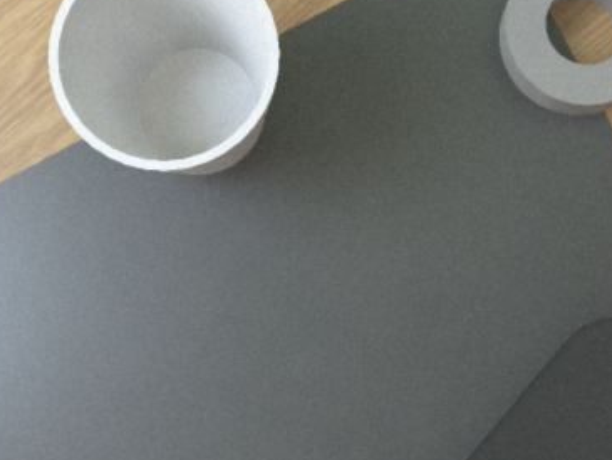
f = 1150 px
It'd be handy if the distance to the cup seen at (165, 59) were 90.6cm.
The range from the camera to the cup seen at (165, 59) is 46.5cm.
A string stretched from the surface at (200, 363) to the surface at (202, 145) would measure 8.6cm.
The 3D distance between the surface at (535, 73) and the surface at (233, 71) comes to 11.9cm.
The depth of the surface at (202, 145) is 46.1cm.
